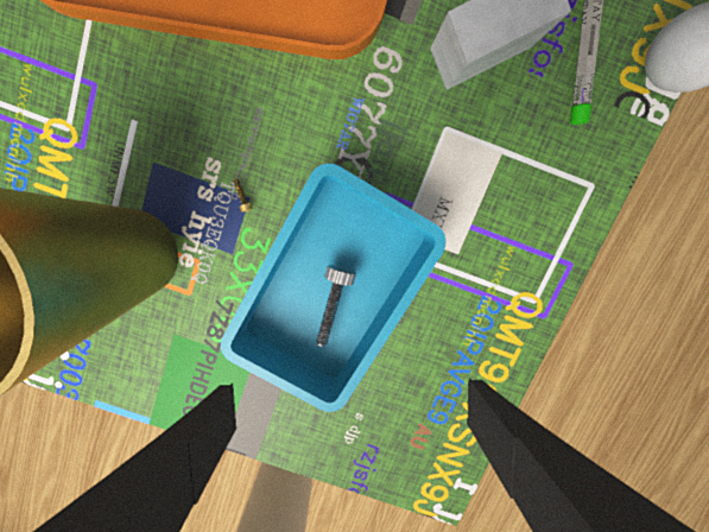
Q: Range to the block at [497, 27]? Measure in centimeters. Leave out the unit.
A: 15.6
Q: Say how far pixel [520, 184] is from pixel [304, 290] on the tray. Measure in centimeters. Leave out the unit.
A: 15.3
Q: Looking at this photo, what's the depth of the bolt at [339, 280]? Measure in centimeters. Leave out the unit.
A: 19.2
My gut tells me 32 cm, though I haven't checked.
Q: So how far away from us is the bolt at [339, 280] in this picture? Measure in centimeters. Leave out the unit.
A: 19.2
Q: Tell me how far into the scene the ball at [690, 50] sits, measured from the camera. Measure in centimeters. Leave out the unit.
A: 16.2
